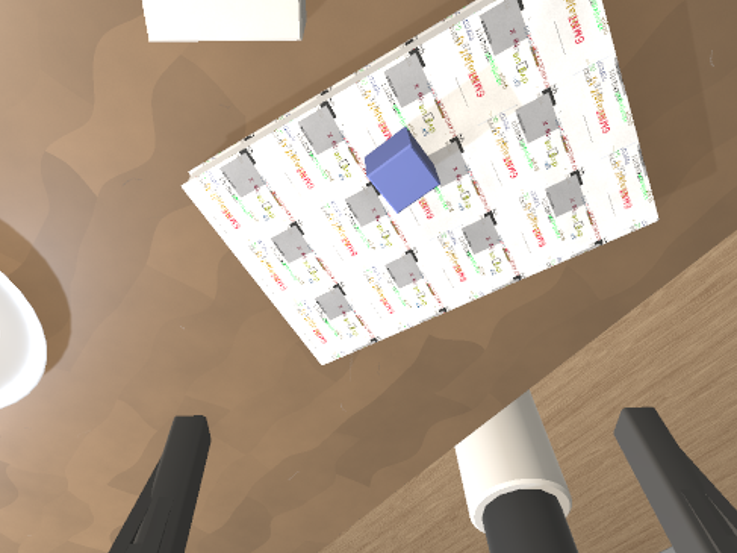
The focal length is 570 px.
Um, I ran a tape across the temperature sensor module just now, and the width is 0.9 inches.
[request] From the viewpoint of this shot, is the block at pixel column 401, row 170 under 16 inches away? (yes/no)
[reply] yes
